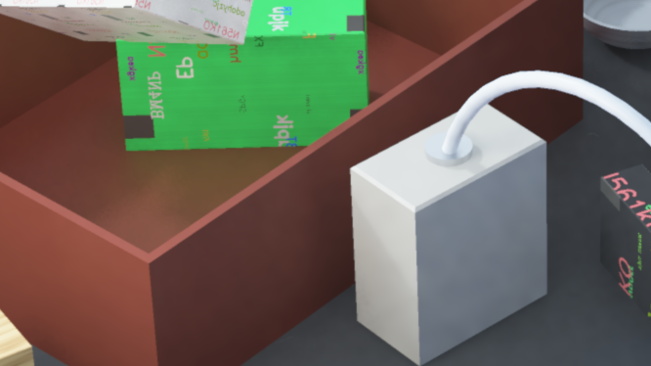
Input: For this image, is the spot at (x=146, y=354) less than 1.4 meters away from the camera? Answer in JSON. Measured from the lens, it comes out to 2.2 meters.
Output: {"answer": false}
